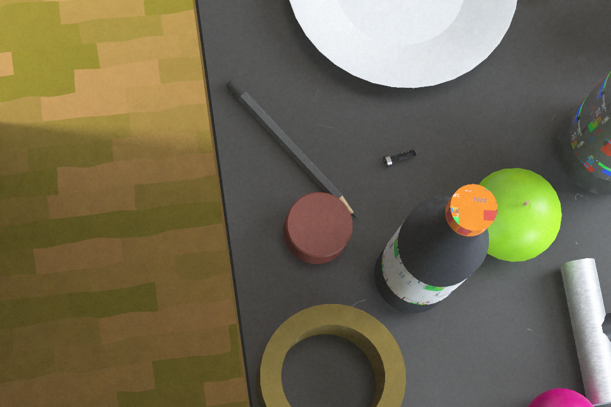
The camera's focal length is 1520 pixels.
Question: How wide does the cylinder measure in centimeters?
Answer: 5 cm.

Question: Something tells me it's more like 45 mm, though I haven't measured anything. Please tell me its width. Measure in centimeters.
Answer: 5 cm.

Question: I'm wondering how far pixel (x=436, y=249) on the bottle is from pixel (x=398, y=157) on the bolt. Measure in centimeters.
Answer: 19.3 cm.

